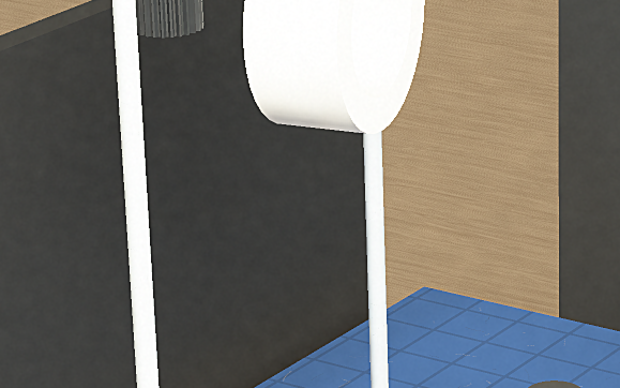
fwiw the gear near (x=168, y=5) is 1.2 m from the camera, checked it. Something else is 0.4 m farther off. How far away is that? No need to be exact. 1.6 m
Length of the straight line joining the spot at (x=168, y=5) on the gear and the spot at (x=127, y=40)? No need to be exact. 0.05 m
